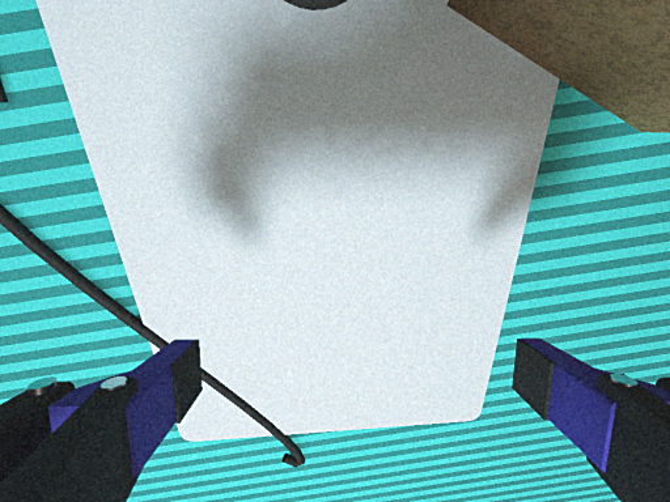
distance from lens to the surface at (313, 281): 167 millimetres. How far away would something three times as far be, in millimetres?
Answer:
501
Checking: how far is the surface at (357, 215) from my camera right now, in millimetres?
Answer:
154
